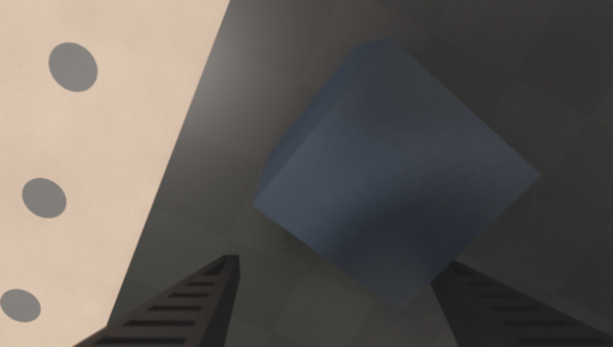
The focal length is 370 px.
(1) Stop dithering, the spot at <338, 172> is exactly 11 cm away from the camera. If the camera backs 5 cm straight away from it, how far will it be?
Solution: 16 cm.
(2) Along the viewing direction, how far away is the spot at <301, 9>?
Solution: 15.4 cm.
